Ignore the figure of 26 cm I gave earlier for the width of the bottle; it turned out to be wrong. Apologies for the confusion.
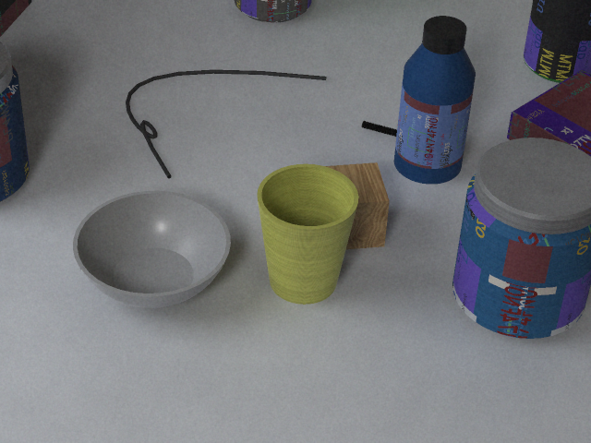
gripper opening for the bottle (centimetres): 5
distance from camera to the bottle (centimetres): 95
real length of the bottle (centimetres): 13
